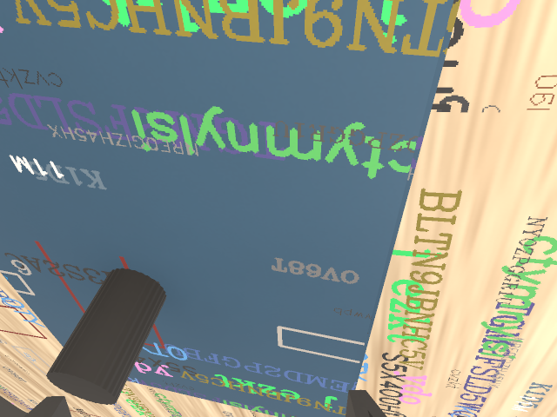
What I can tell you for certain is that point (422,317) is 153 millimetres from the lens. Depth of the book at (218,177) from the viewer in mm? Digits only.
85

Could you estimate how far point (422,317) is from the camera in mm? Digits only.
153

